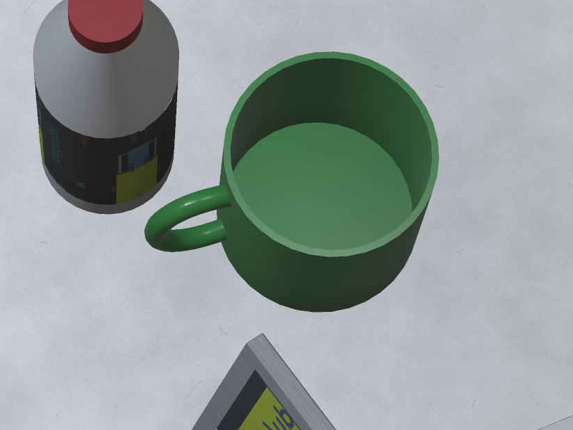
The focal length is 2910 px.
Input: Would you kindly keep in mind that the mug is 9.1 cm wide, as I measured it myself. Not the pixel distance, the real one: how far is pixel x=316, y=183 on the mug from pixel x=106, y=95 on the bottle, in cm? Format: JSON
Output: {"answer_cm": 16.9}
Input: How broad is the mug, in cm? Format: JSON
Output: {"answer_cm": 9.1}
